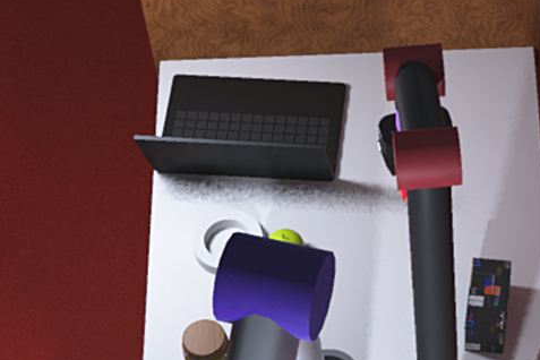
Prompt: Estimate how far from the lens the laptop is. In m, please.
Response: 3.26 m.

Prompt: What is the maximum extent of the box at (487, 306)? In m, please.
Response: 0.14 m.

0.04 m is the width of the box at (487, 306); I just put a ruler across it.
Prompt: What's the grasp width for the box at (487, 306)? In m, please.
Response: 0.04 m.

